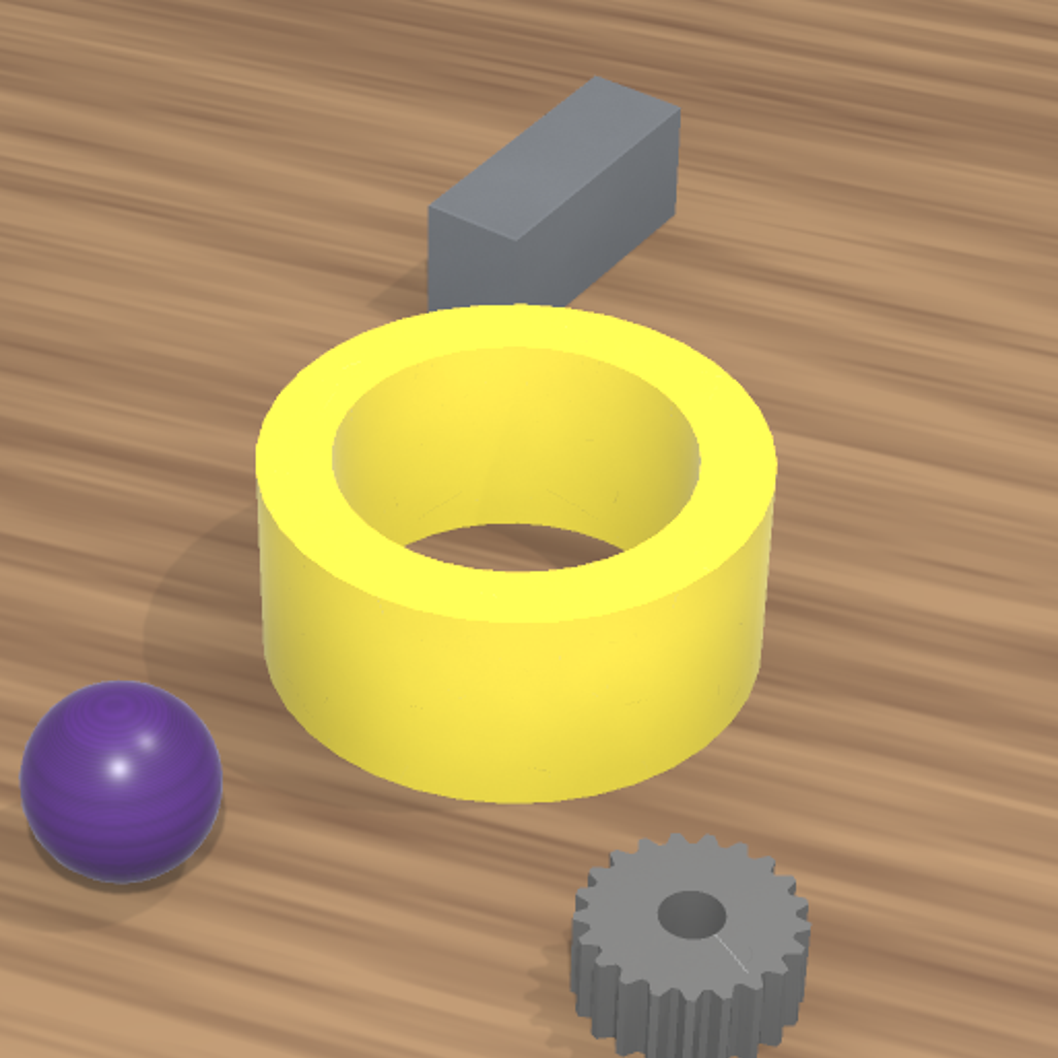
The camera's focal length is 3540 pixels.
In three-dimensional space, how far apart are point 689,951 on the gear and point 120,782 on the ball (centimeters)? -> It's about 11.3 centimetres.
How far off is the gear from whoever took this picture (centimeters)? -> Roughly 66.3 centimetres.
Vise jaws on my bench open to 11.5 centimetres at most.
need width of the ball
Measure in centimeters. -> It's about 3.9 centimetres across.
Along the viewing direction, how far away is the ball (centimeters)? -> Maybe 67.6 centimetres.
